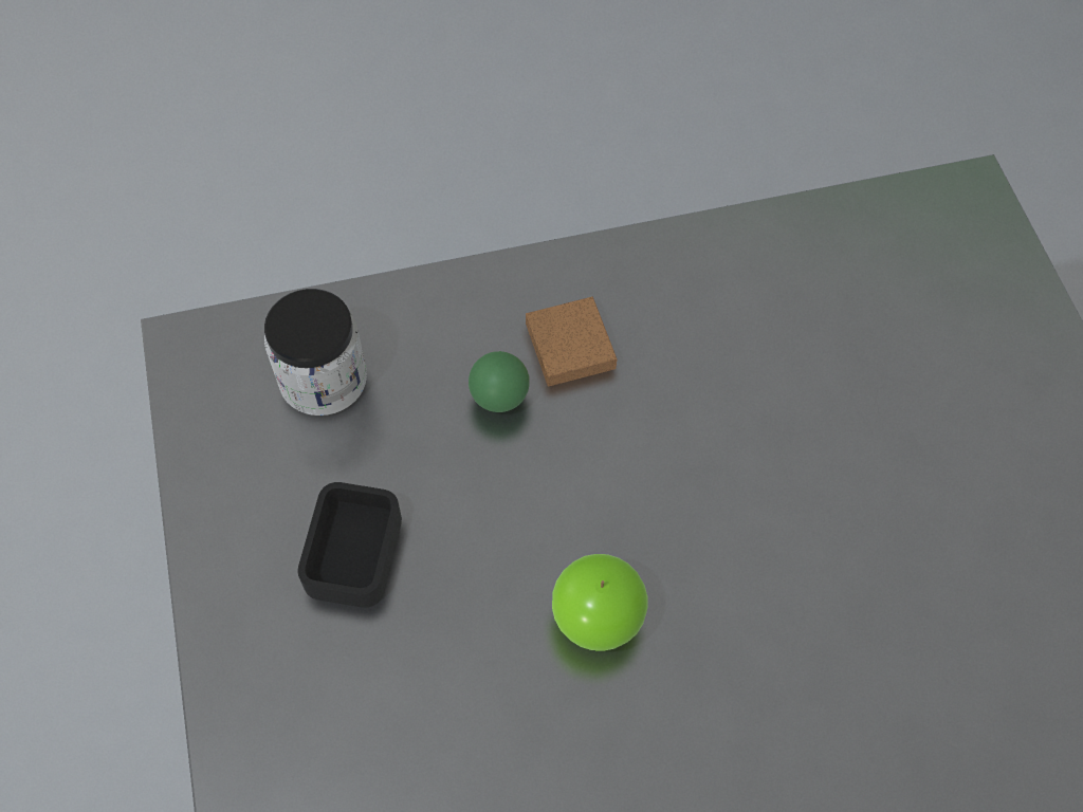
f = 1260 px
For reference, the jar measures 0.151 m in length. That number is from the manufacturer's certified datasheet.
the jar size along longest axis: 0.151 m
